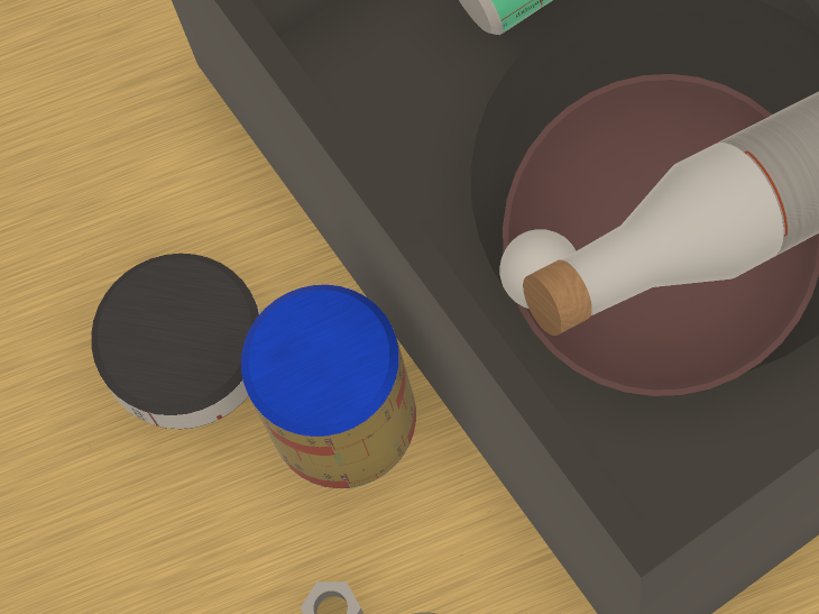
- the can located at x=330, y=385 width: 71 millimetres
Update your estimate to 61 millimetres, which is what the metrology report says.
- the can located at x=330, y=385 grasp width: 61 millimetres
